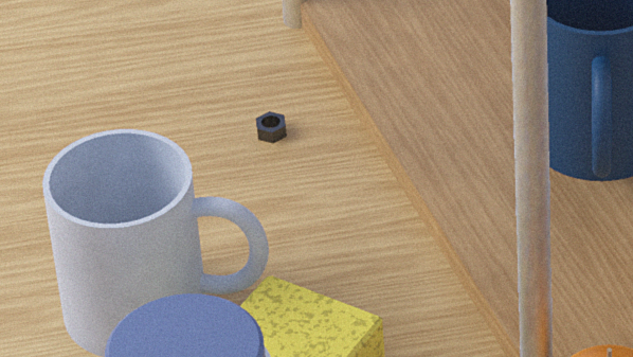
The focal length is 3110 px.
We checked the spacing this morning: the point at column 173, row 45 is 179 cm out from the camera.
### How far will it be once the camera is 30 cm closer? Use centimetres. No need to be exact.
149 cm

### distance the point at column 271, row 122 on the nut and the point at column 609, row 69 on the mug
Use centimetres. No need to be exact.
approximately 22 cm

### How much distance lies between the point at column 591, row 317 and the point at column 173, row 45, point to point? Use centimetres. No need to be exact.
approximately 34 cm

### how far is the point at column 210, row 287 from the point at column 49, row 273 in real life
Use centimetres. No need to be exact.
approximately 10 cm

